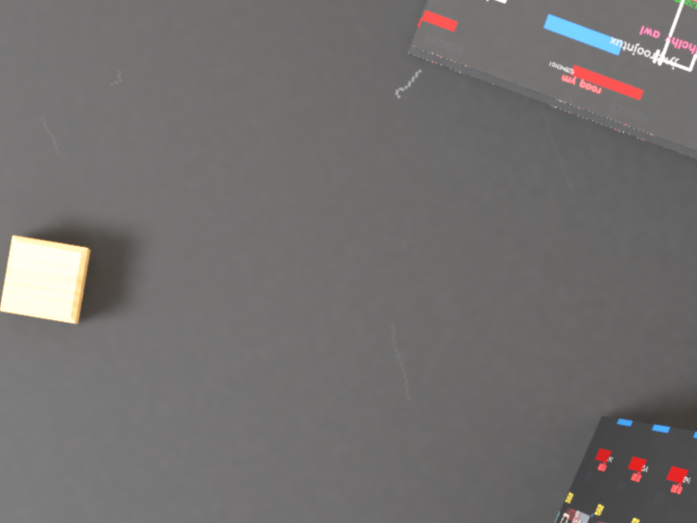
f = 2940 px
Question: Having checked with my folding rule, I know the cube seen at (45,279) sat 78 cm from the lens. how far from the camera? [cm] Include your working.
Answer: Depth = 78.0 cm (given)
No estimate is needed, so the answer is 78.0 cm.
